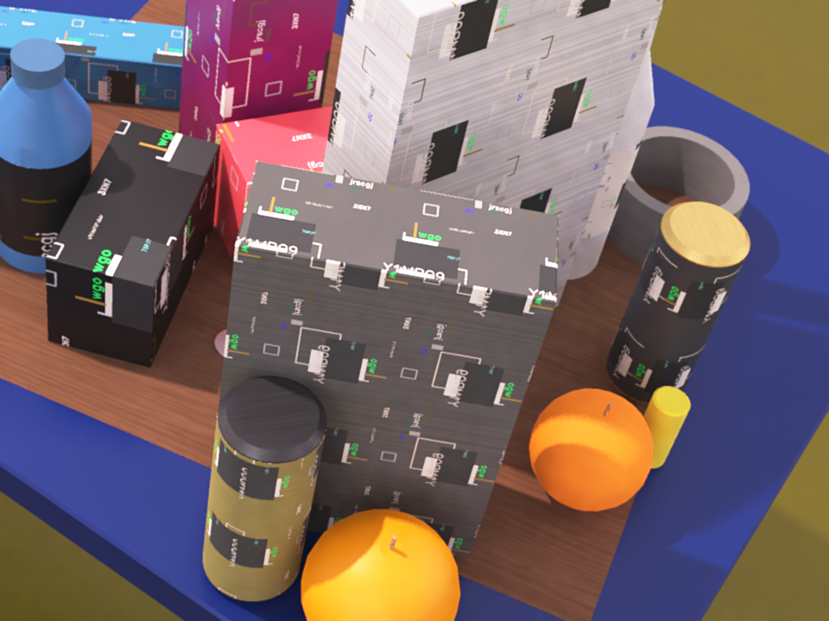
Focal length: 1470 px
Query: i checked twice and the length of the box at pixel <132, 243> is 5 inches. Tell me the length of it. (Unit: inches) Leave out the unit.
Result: 5
